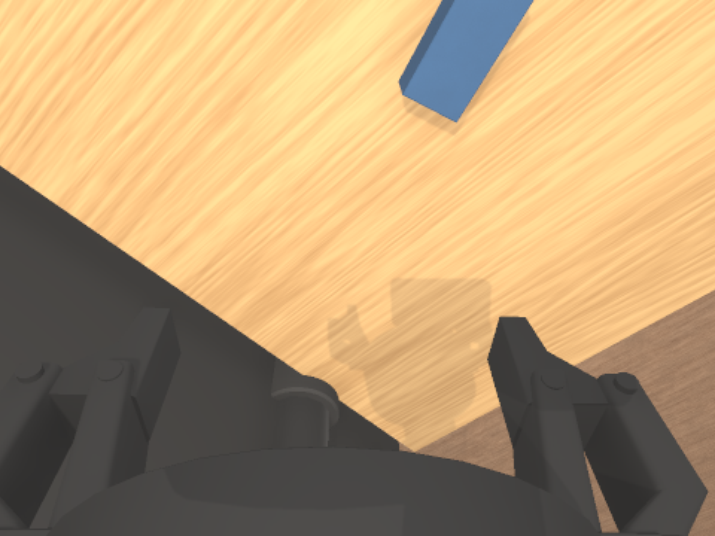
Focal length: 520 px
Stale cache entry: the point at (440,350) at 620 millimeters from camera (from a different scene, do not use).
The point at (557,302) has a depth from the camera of 518 millimeters.
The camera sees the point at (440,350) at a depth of 553 millimeters.
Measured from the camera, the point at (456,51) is 343 millimeters away.
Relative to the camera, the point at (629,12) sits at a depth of 363 millimeters.
